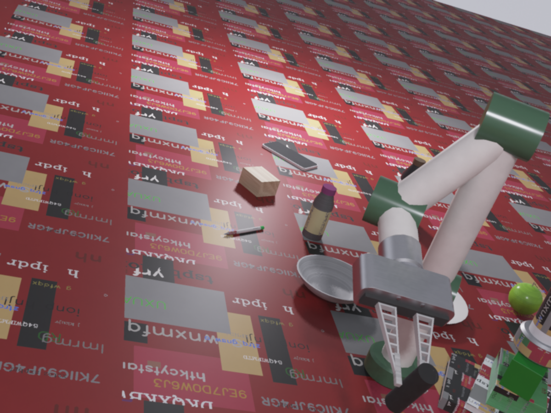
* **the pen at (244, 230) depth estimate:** 152 centimetres
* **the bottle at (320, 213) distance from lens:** 156 centimetres
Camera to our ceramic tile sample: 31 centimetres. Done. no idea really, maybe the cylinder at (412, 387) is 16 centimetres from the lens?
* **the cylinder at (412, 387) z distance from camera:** 85 centimetres
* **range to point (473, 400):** 119 centimetres
